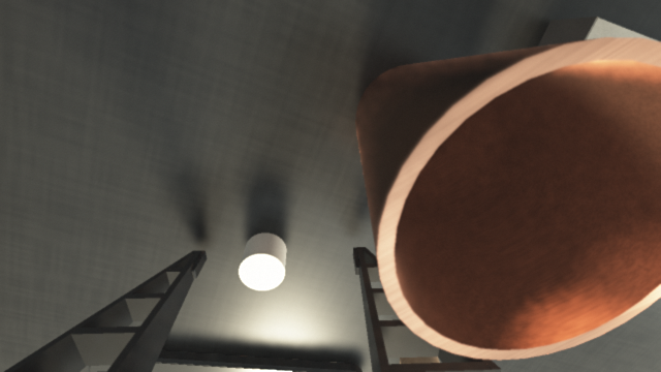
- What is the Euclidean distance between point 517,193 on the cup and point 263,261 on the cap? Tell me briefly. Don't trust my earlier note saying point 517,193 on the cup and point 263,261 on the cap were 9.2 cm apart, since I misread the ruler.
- Roughly 10.6 cm.
